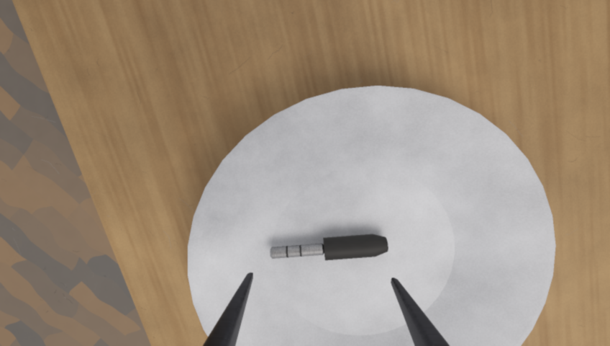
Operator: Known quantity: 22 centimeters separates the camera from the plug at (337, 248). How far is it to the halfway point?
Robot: 11 centimeters
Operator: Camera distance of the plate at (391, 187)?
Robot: around 22.7 centimeters
